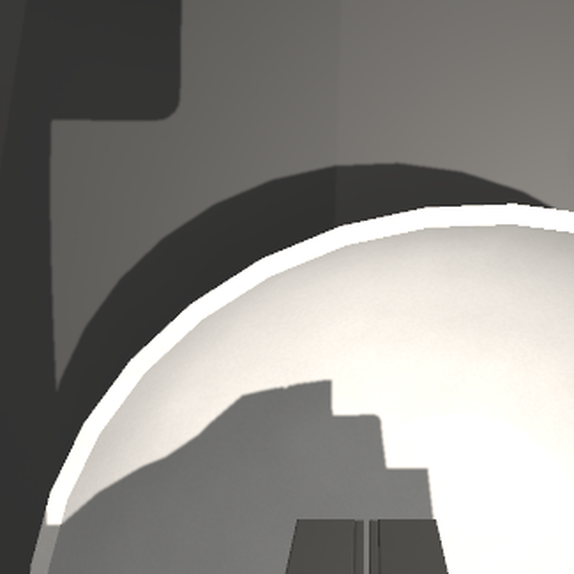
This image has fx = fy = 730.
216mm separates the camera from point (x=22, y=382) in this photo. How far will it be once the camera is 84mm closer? 132mm
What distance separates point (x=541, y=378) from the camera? Approx. 188mm
